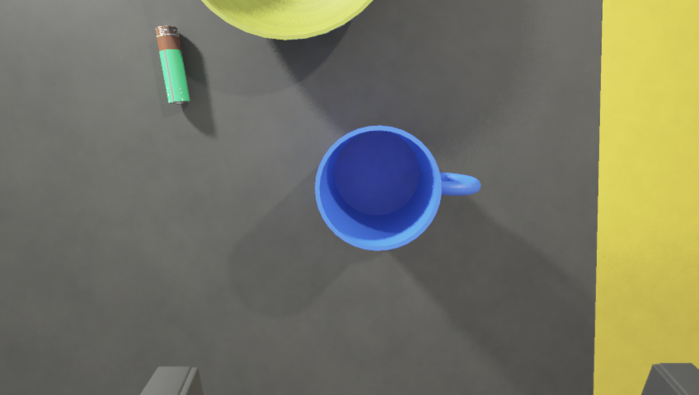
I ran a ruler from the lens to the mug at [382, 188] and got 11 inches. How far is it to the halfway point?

5.5 inches.

